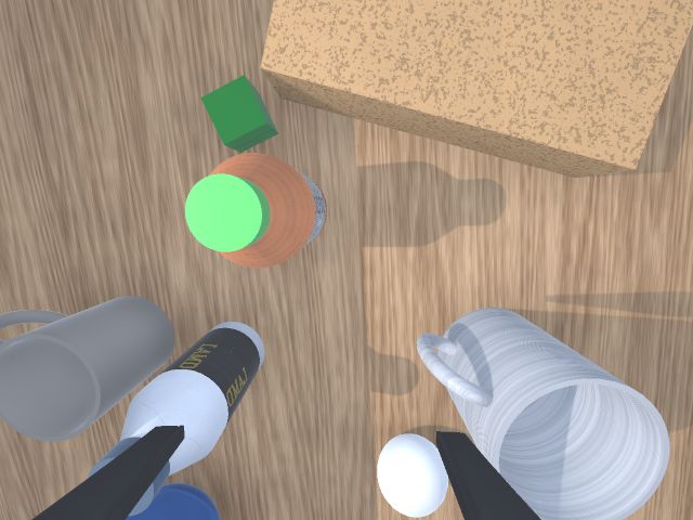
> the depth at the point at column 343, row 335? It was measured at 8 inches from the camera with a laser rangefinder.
8 inches
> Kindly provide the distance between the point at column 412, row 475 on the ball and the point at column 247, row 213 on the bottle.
6.6 inches
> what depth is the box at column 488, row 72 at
5.5 inches
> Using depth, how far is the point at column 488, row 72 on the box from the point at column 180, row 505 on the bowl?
12.4 inches
